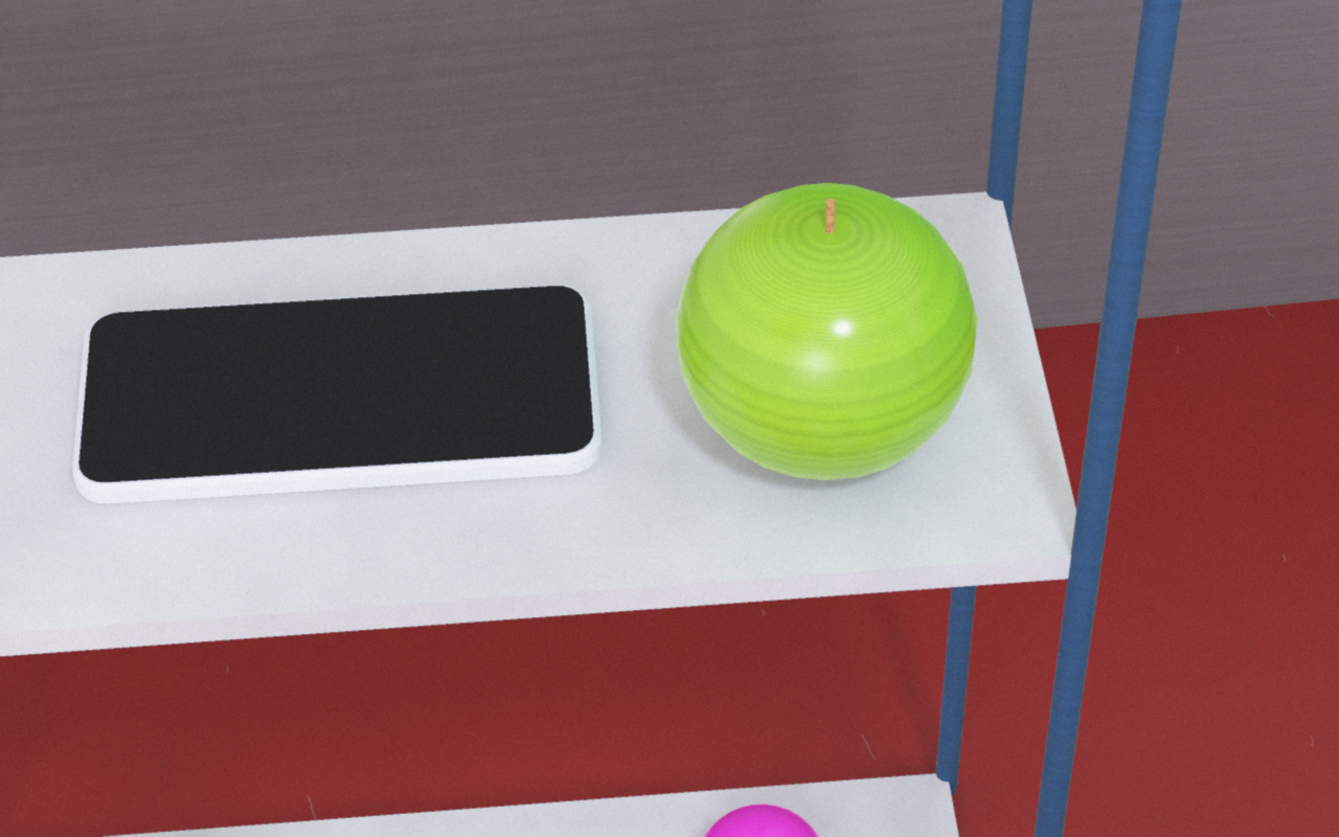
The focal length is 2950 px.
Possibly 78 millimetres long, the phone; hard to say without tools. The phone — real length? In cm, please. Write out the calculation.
Distance from the camera: about 85.5 cm
Opposite edges: (78, 409), (596, 377)
Apparent span = sqrt((596 - 78)^2 + (409 - 377)^2) = 519 px
Real span = distance from the camera * apparent span / focal length = 85.5 * 519 / 2950 = 15.0 cm
